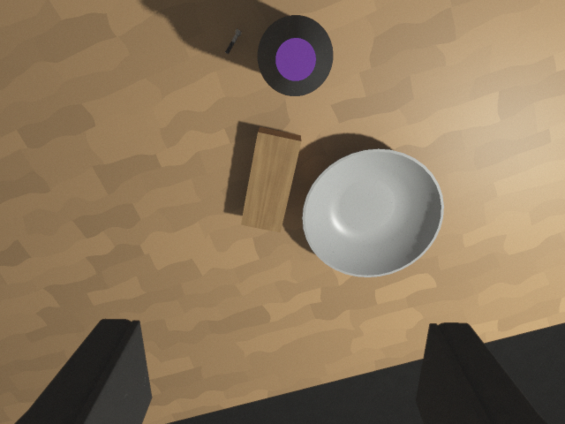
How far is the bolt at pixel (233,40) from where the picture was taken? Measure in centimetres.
About 44 centimeters.
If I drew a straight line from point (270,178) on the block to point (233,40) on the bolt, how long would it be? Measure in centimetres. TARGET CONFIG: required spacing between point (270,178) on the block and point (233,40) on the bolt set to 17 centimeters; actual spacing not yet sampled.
About 16 centimeters.
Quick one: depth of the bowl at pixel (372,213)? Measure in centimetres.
About 52 centimeters.
